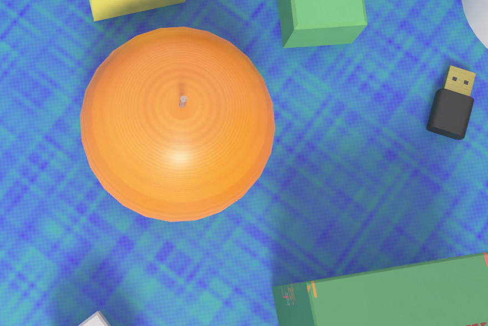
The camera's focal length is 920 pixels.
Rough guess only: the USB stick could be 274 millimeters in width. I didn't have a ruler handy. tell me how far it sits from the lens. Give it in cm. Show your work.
Actual size ≈ 1.7 cm
Edge pixels: (434, 97), (472, 107)
Apparent size = √((472 - 434)² + (107 - 97)²) = 39 px
Depth = focal length · actual size / apparent size = 920 · 1.7 / 39 = 40.1 cm
